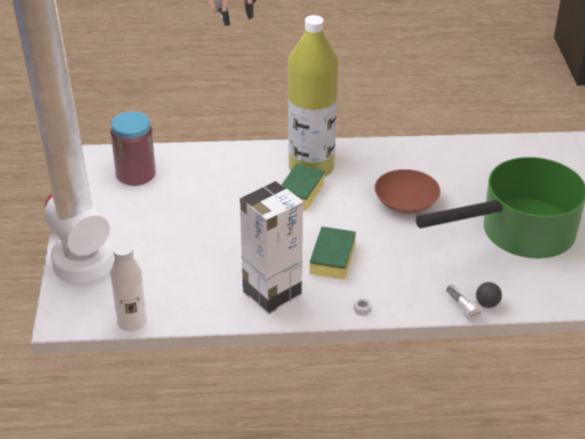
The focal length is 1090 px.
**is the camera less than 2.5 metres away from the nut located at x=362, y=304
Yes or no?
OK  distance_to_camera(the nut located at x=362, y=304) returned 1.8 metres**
Yes

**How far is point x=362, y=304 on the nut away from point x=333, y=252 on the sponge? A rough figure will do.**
Approx. 0.1 metres

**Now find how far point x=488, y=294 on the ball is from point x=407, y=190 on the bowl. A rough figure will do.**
Approx. 0.3 metres

